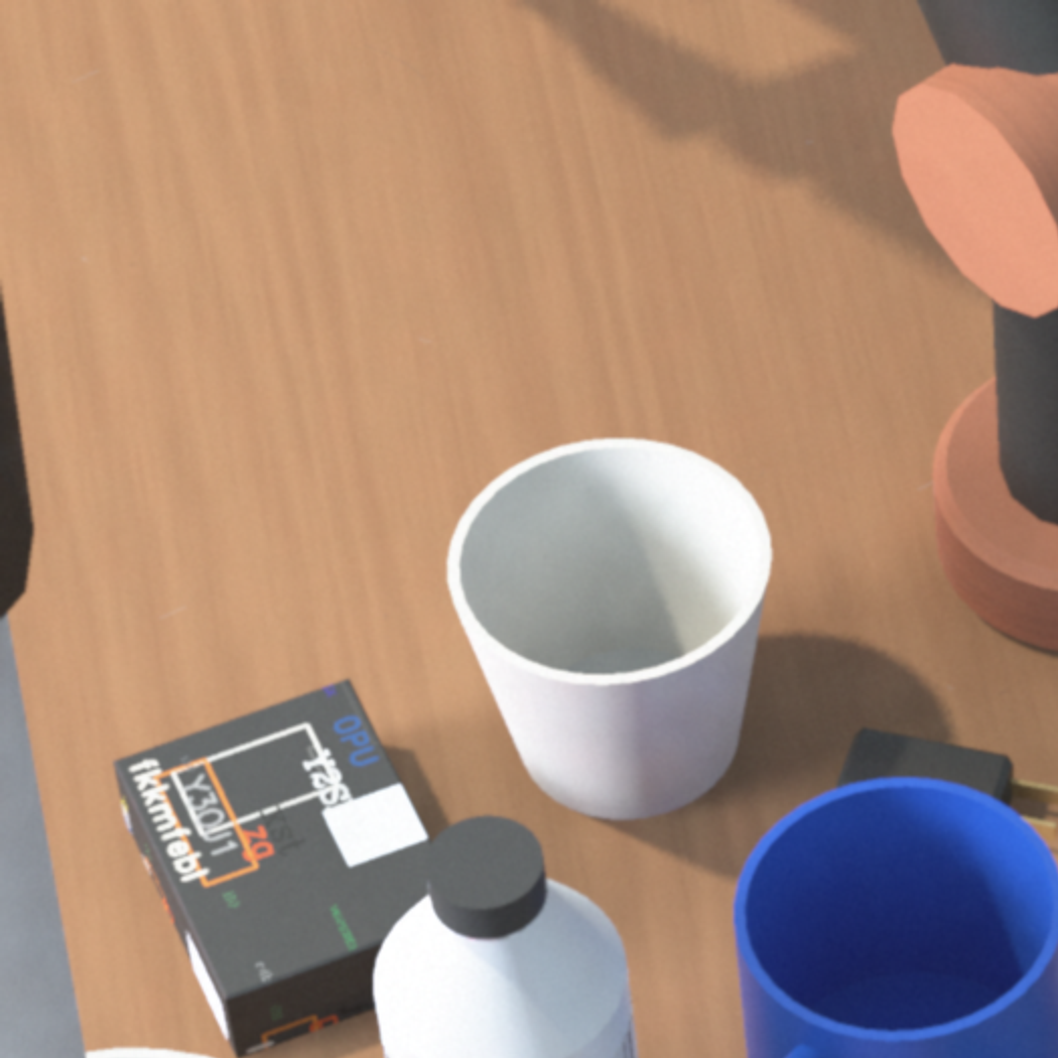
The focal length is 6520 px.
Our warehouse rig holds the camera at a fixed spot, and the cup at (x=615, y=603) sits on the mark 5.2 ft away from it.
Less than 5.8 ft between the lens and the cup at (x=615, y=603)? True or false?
True.
